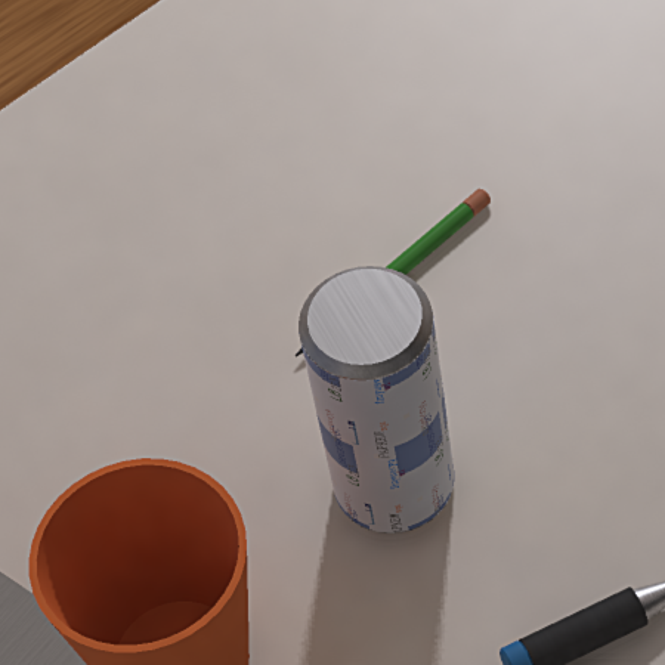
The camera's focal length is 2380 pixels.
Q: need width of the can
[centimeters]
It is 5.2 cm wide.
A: 5.2 cm
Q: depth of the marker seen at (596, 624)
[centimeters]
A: 99.3 cm
